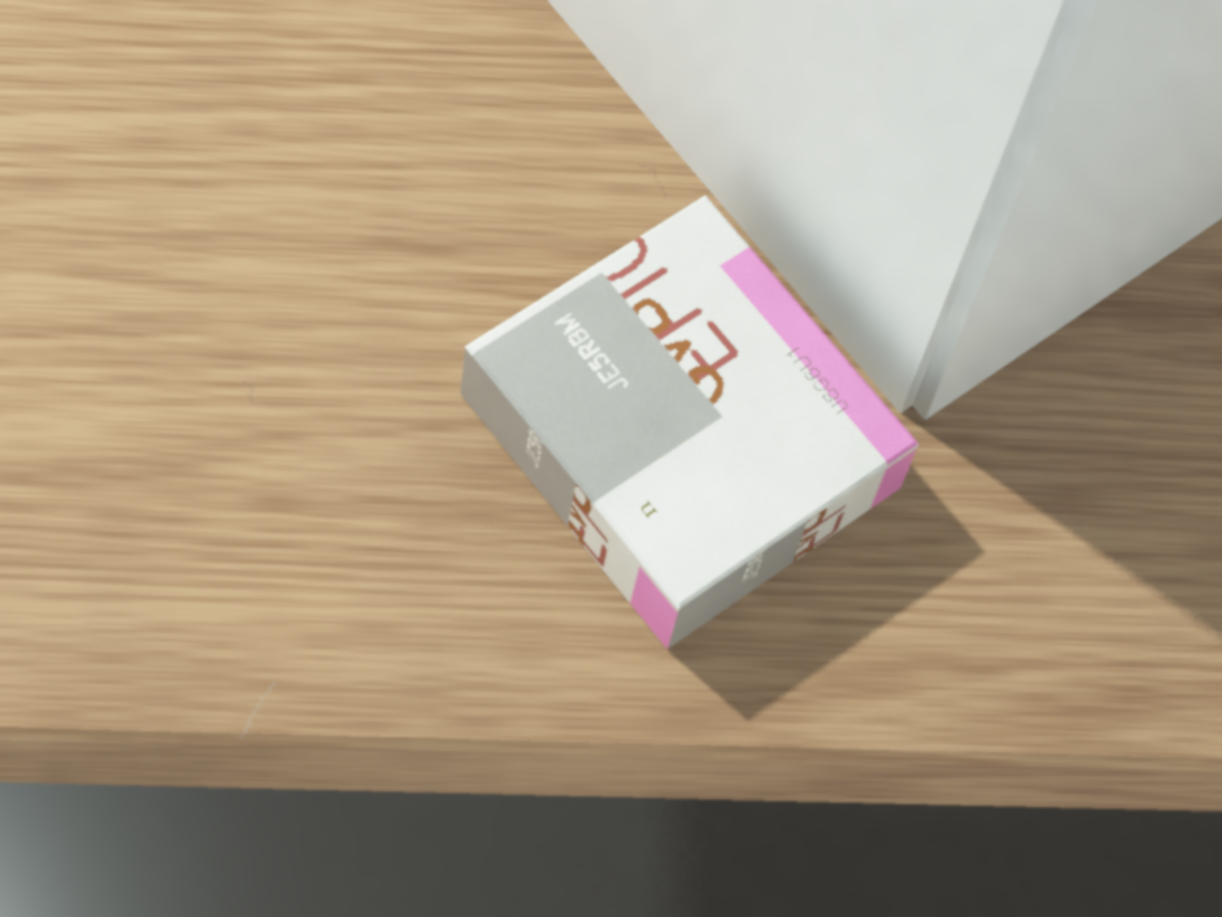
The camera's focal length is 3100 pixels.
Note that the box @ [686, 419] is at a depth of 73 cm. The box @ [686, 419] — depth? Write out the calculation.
Distance = 73.0 cm (from the question)
So the depth is 73.0 cm.
